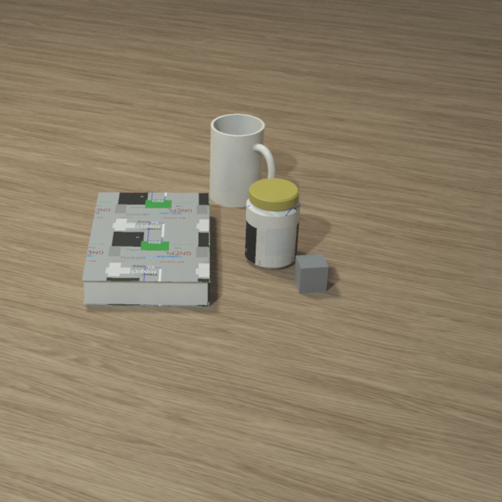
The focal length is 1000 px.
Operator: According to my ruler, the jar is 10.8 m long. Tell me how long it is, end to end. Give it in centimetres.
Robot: About 10.8 cm, going by the photo. Is 10.8 m a typo?
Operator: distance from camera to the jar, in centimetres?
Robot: Depth: 116.9 cm.
